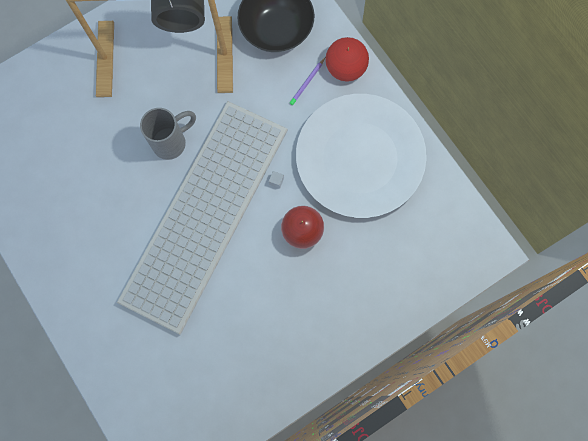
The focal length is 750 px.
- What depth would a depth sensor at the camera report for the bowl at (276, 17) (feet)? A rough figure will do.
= 5
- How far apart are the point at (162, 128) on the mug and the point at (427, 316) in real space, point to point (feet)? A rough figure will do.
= 2
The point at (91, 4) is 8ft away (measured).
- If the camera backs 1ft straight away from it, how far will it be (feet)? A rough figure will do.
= 9
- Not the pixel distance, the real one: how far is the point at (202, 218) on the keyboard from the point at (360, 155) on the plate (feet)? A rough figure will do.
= 1
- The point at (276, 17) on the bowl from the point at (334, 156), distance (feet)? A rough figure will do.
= 1
